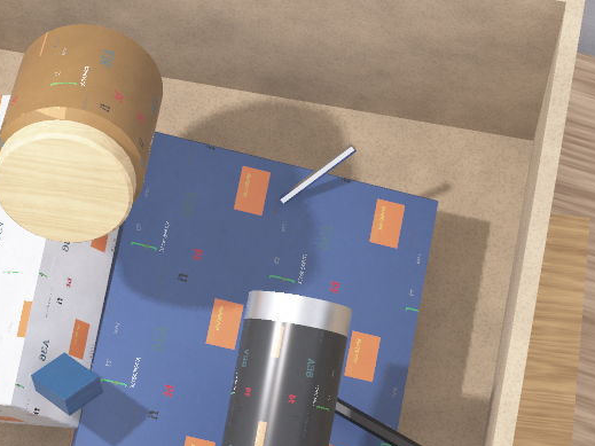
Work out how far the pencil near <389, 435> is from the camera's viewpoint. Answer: 1.32 meters
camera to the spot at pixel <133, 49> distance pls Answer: 1.26 meters
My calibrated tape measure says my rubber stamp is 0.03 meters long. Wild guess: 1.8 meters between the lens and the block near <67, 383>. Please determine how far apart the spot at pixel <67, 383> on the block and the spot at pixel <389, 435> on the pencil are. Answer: 0.19 meters
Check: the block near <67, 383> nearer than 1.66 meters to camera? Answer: Yes
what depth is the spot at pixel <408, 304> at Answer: 1.37 meters
